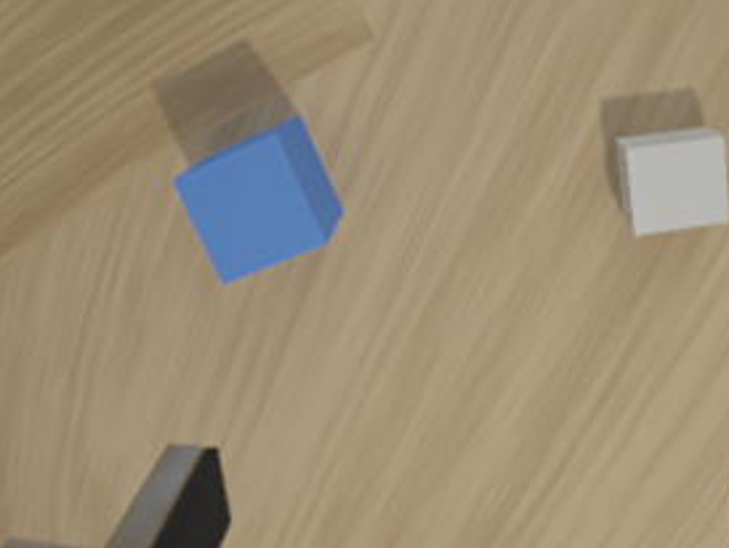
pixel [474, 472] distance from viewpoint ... 12.8 inches
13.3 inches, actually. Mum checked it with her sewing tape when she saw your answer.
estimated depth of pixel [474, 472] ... 13.3 inches
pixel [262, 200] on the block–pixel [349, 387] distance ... 3.9 inches
